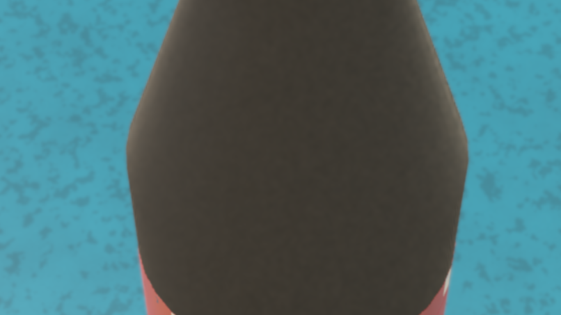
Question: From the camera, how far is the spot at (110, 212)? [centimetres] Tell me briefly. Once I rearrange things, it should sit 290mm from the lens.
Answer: About 38.5 centimeters.

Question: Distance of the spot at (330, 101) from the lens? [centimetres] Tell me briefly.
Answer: Somewhere near 18.2 centimeters.

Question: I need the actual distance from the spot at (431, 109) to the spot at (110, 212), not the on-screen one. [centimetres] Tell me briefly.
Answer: roughly 20.5 centimeters

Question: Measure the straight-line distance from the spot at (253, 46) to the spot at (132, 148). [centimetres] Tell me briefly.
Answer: Around 4.1 centimeters, point to point.

